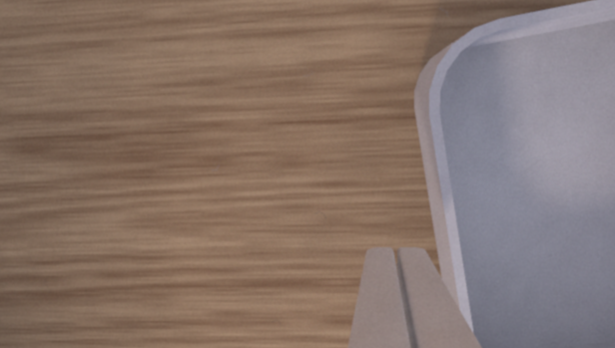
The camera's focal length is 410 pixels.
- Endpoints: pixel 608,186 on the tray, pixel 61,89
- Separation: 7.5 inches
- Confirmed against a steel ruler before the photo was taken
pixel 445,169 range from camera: 3.7 inches
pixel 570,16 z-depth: 3.3 inches
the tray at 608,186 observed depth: 4.9 inches
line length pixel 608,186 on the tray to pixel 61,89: 7.5 inches
